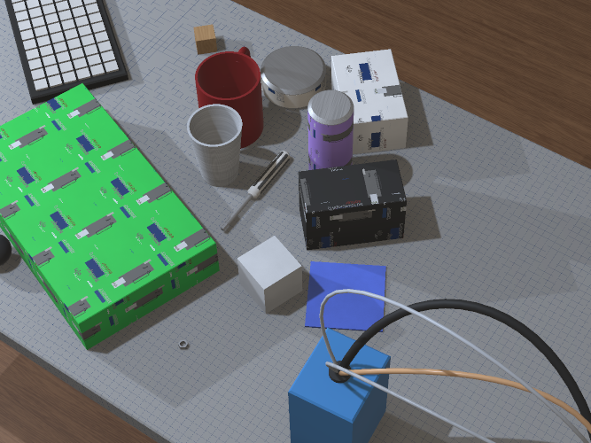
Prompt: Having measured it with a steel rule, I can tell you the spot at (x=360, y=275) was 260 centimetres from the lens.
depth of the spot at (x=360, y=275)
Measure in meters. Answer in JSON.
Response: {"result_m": 2.6}

